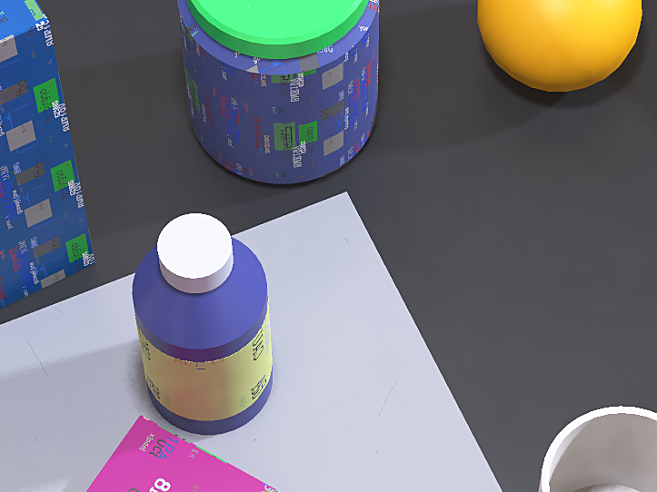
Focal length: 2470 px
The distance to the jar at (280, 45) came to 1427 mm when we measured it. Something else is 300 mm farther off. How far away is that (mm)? 1727 mm.
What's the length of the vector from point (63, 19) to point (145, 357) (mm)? 297 mm.
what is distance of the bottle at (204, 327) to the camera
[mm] 1370 mm.
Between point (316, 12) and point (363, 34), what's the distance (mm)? 38 mm.
